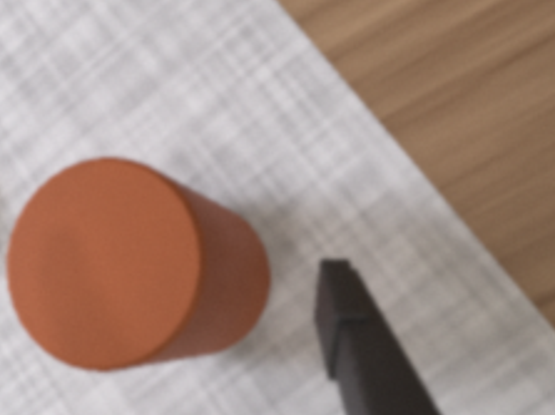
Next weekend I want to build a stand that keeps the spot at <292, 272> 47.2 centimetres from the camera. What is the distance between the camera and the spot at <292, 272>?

27.1 centimetres

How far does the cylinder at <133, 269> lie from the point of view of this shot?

19.1 centimetres

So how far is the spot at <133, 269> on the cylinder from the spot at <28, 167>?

12.3 centimetres

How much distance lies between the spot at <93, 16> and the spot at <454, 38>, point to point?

13.2 centimetres

